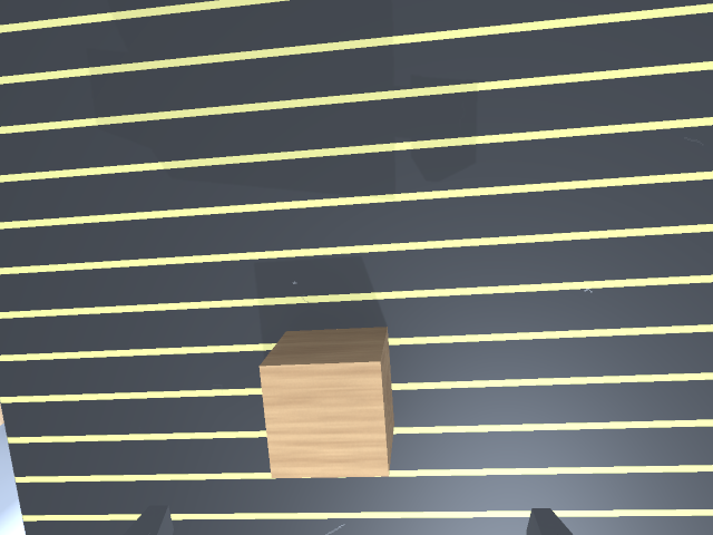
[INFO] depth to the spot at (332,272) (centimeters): 24.9
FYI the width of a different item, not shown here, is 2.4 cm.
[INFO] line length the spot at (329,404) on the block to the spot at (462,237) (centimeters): 8.4
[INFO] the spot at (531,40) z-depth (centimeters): 22.4
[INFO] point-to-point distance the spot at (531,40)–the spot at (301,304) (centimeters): 13.7
